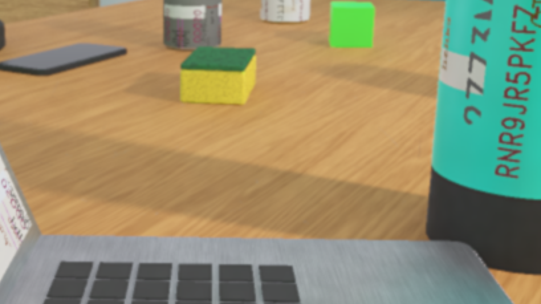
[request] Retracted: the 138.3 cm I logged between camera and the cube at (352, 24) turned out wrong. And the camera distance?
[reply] 99.3 cm.
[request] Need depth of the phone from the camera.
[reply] 90.5 cm.
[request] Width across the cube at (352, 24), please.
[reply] 5.2 cm.
